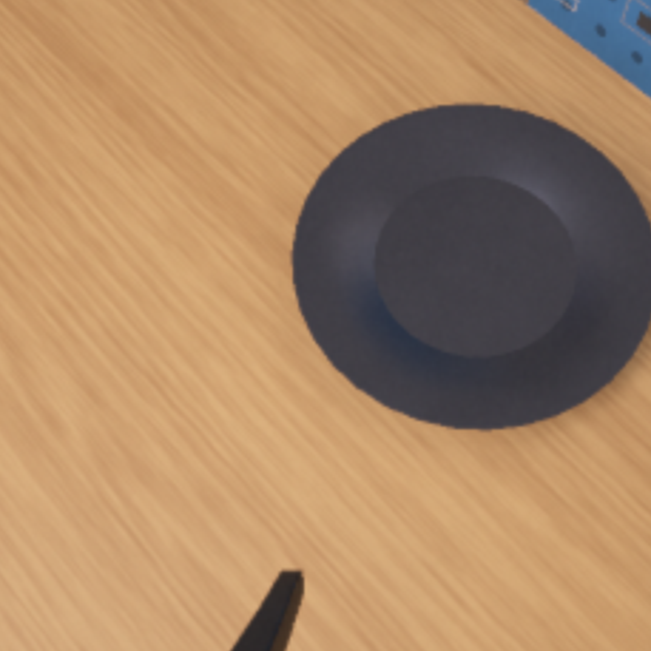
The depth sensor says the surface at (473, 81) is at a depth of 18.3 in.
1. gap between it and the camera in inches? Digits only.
18.3
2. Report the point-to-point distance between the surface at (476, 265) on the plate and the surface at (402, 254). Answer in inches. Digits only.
1.6
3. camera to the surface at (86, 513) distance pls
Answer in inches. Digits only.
15.4
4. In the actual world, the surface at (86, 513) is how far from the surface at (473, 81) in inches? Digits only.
12.5
